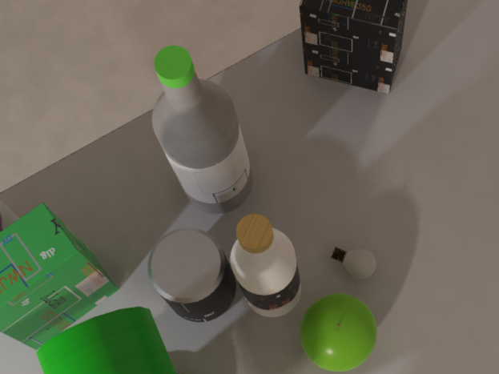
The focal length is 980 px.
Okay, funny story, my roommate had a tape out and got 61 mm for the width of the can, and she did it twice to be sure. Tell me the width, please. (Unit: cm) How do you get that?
Actual size ~ 6.1 cm (given)
Answer: 6.1 cm
